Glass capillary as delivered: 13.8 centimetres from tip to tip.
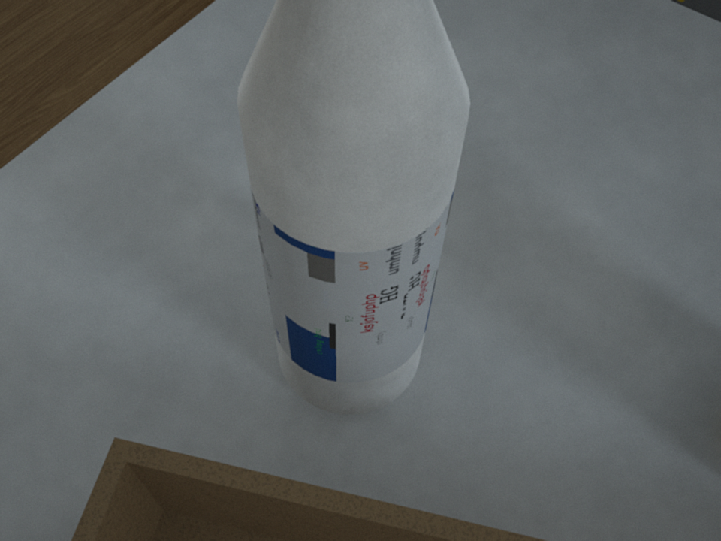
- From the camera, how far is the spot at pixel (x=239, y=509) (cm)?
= 32
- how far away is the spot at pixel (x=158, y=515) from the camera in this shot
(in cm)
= 35.1
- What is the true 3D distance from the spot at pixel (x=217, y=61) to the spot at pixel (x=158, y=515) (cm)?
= 30.5
